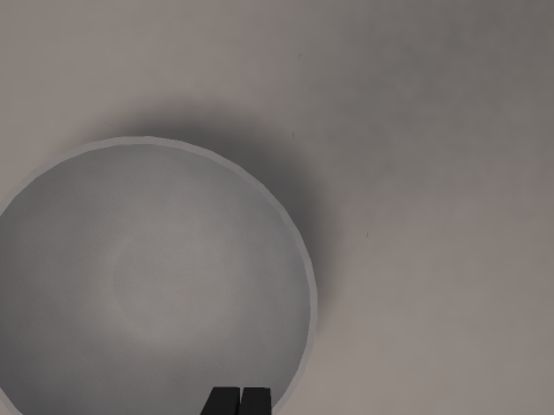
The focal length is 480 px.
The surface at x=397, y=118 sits 23.7 cm from the camera.
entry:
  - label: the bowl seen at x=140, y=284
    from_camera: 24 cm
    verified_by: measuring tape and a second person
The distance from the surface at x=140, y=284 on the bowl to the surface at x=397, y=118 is 14.9 cm.
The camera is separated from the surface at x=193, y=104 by 23.4 cm.
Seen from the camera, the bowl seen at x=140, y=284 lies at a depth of 24 cm.
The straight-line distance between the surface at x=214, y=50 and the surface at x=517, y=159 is 15.8 cm.
